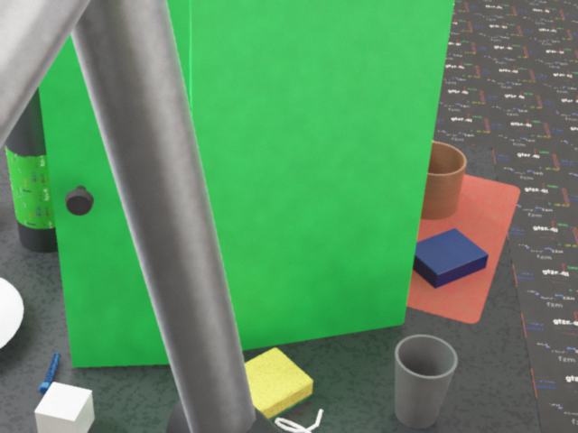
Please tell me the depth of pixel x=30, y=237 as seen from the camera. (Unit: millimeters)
1229 mm.
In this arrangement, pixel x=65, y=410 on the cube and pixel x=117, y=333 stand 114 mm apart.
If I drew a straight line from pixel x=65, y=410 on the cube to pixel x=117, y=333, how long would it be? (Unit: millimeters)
114 mm.
